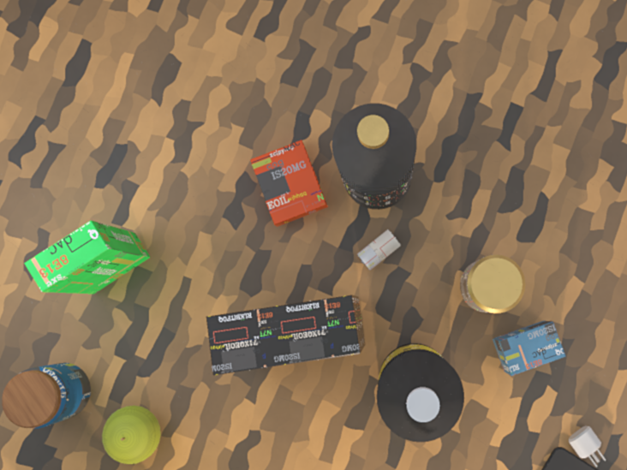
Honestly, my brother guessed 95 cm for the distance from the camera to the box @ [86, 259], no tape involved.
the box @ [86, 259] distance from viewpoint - 103 cm
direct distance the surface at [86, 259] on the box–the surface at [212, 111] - 29 cm
